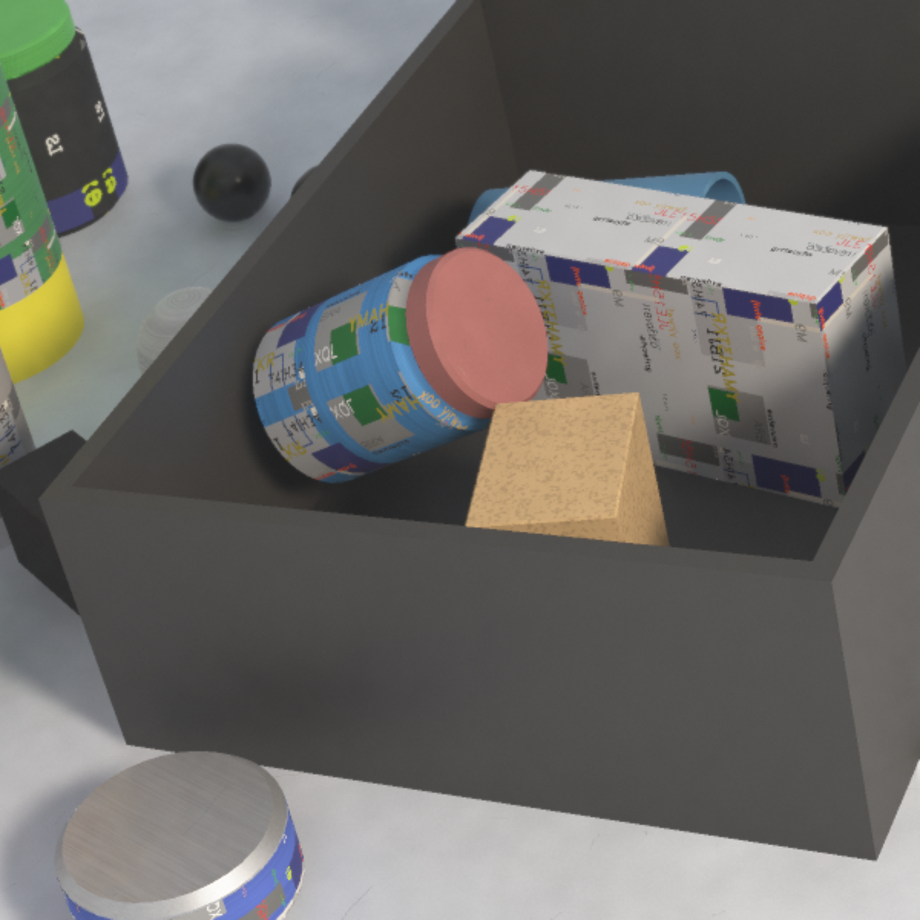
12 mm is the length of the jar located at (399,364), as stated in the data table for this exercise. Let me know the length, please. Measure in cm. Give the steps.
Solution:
12 mm can't be right, so I'll go by the picture.
Depth ≈ 106.6 cm
Endpoints: (265, 427), (537, 305)
Apparent size = √((537 − 265)² + (427 − 305)²) = 298 px
Focal length ≈ 2720 px
True size = depth × apparent size ÷ focal length = 106.6 × 298 ÷ 2720 = 11.7 cm
